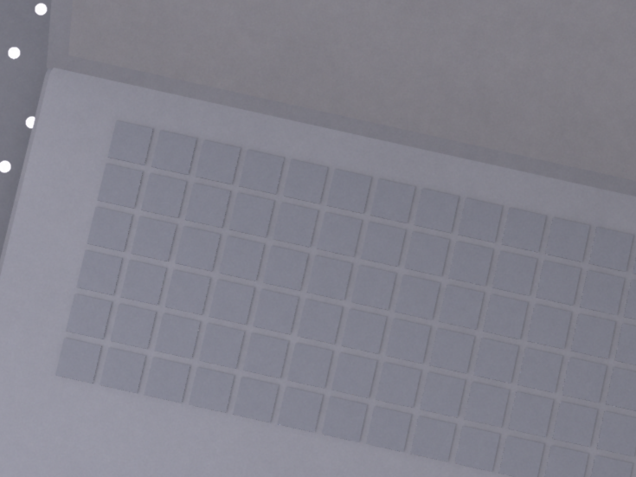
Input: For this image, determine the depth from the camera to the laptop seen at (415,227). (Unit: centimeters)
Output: 112.6 cm
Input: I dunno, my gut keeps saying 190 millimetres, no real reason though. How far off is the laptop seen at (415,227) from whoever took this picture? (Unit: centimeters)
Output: 112.6 cm
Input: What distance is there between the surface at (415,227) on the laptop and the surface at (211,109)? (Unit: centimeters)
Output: 10 cm
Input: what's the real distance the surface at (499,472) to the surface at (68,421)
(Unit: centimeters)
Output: 18.1 cm
